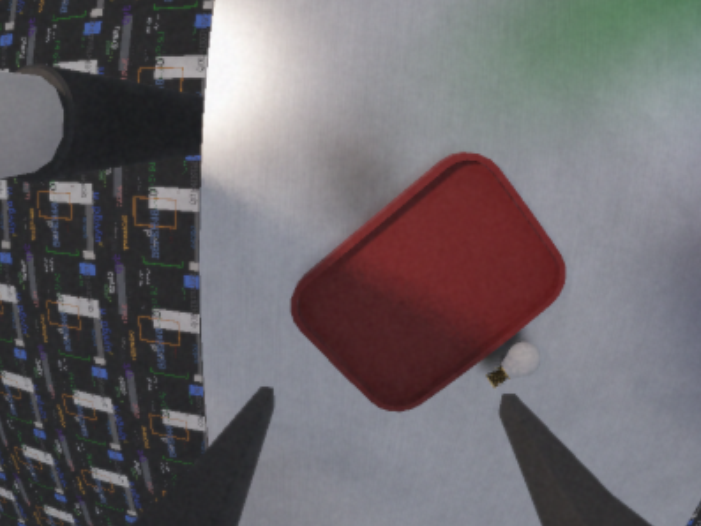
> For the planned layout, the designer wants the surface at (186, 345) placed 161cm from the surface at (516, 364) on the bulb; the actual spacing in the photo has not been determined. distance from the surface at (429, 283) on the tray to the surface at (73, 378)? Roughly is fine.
153cm
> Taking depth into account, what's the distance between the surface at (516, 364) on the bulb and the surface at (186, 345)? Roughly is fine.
120cm
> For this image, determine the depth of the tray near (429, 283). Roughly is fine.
31cm
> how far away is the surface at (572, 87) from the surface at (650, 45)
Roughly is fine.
8cm
